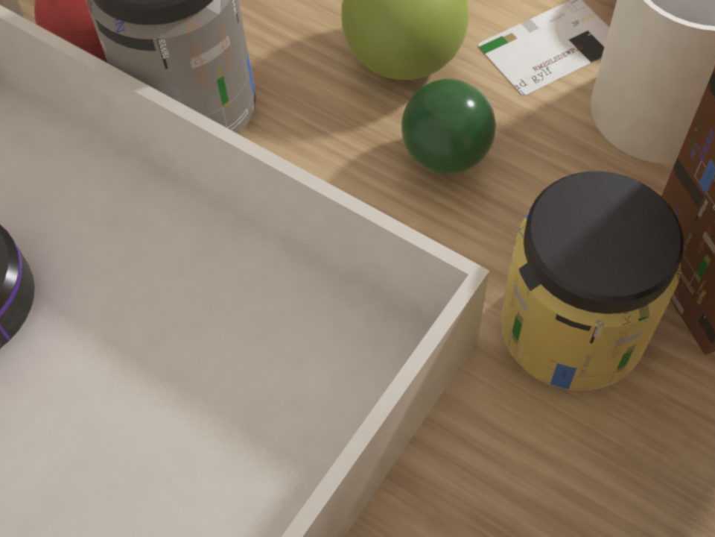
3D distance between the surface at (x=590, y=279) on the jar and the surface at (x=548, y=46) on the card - 260 mm
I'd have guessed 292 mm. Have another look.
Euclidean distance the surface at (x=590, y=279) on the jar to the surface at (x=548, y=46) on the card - 260 mm
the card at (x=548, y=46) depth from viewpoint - 644 mm
